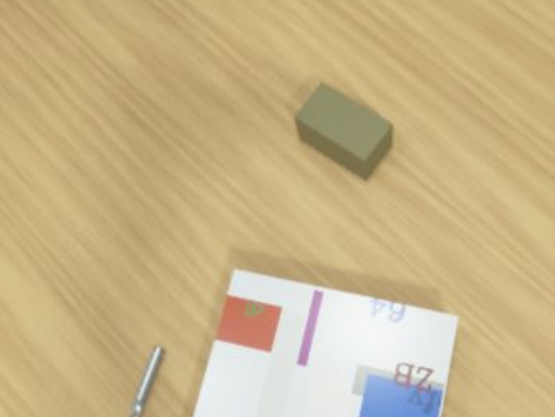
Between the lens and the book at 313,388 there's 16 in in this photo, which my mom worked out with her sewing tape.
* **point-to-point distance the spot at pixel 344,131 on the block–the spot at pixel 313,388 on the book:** 6.2 in.
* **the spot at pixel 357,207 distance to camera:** 18.7 in.
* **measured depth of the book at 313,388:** 16 in.
